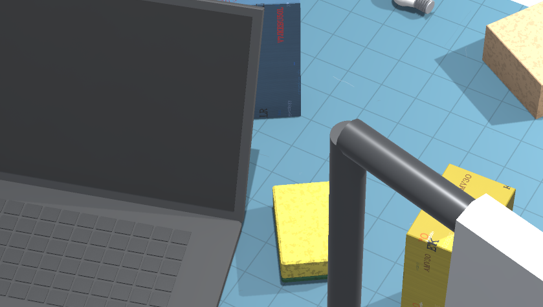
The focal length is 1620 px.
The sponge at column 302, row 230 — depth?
It's about 5.1 ft away.

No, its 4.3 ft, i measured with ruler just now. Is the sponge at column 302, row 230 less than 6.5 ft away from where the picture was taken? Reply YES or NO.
YES

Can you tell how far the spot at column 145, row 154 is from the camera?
Depth: 4.4 ft.

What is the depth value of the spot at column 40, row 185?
The camera is 4.5 ft from the spot at column 40, row 185.

